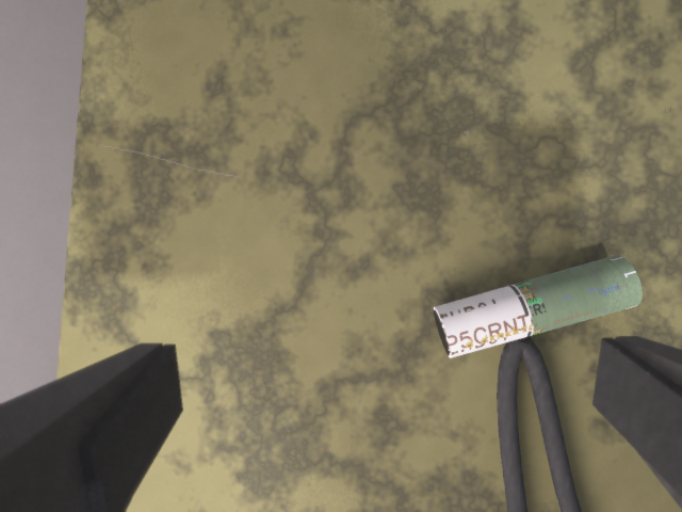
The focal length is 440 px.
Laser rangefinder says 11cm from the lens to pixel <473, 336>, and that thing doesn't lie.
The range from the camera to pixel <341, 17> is 12.7cm.
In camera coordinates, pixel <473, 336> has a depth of 11cm.
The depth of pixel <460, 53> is 12.4cm.
